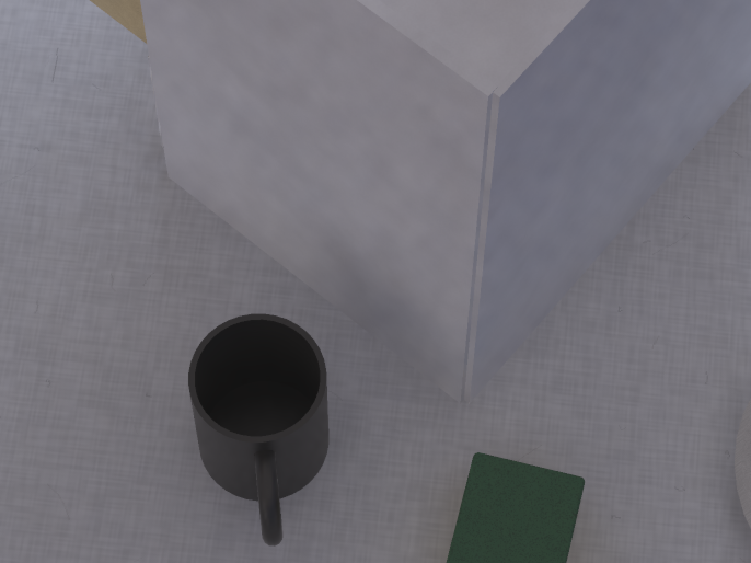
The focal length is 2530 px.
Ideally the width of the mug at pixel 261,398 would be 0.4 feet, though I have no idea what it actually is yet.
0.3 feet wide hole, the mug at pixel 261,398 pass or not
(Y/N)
Y
